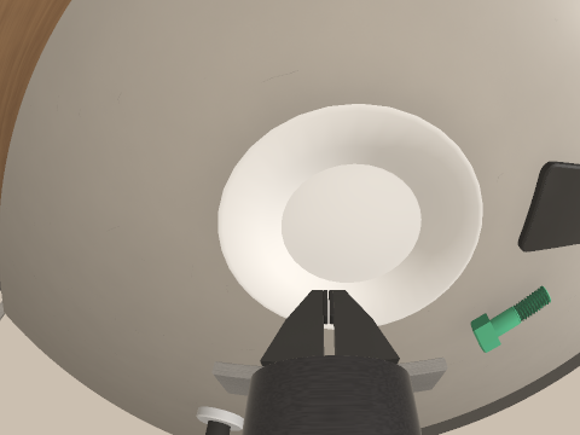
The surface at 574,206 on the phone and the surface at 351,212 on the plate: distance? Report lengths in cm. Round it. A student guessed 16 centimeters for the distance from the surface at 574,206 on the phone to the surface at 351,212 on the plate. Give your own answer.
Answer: 18
